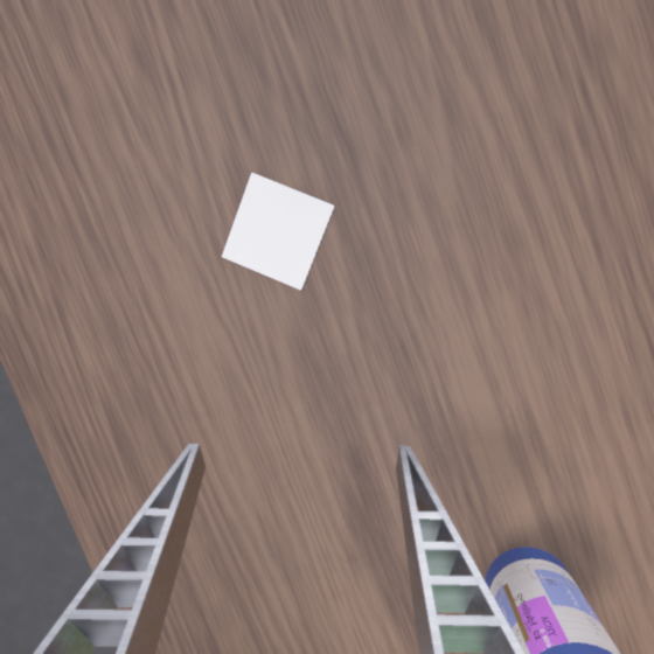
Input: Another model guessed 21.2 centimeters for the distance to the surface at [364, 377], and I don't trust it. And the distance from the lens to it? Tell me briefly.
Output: It's 34.6 centimeters away.
